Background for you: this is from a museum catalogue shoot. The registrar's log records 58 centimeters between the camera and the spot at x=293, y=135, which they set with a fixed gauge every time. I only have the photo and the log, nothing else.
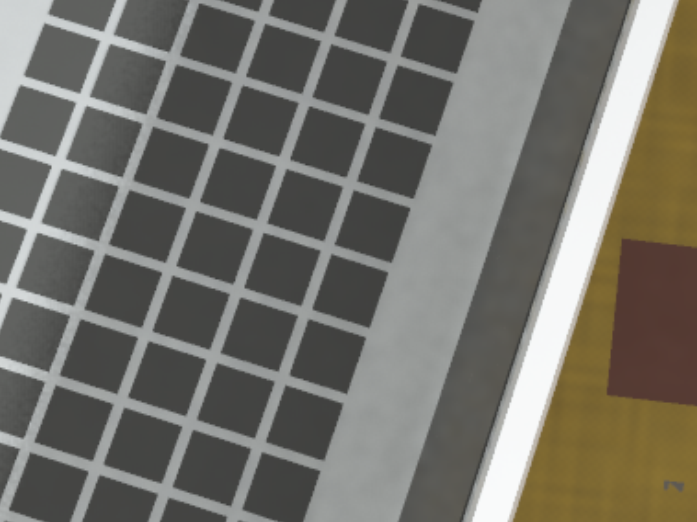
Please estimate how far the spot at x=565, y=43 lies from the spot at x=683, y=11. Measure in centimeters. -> 6.1 centimeters.
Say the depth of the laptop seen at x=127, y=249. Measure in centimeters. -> 57.1 centimeters.
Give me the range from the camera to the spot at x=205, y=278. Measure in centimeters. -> 57 centimeters.
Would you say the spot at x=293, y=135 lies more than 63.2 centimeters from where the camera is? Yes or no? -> No.
